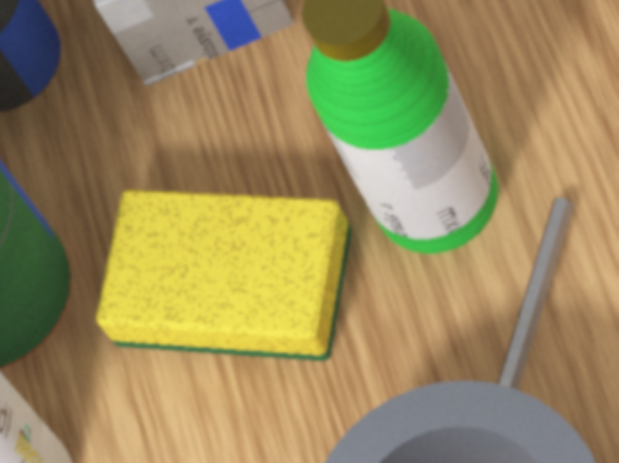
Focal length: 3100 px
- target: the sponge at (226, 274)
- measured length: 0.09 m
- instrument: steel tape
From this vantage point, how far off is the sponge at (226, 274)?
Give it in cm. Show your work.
Physical span ≈ 9.0 cm (from the question)
Edges: (107, 265), (341, 281)
Span in the image = √((341 - 107)² + (281 - 265)²) = 235 px
Distance from the camera = focal length × physical span / span in the image = 3100 × 9.0 / 235 = 118.7 cm
